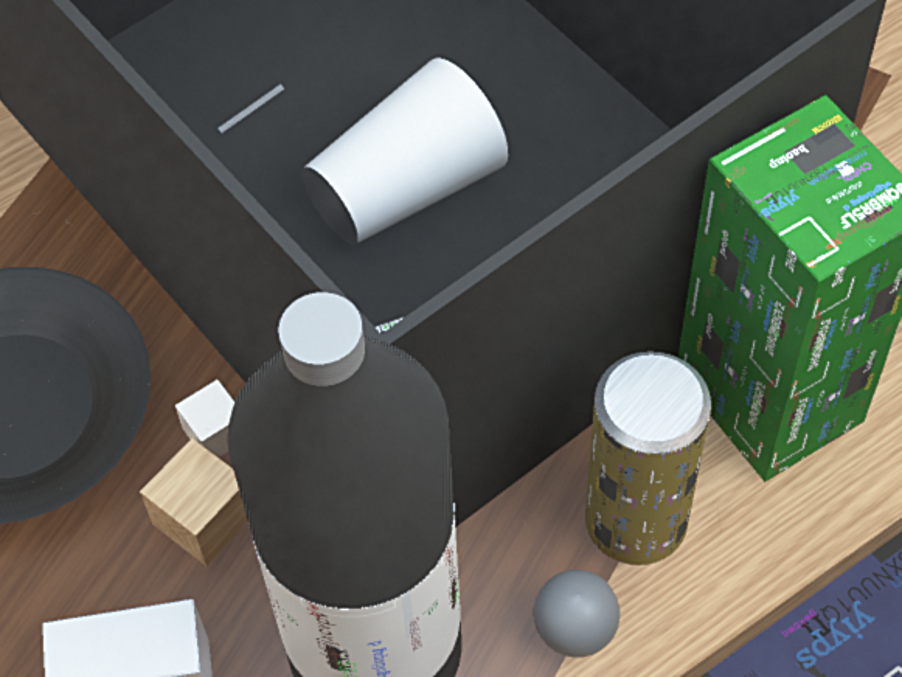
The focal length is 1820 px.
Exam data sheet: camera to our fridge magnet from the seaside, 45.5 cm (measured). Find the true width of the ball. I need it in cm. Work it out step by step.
Depth ≈ 88.6 cm
Endpoints: (534, 614), (620, 614)
Span in pixels = 620 - 534 = 86 px
Physical span = depth · span in pixels / focal length = 88.6 · 86 / 1820 = 4.2 cm
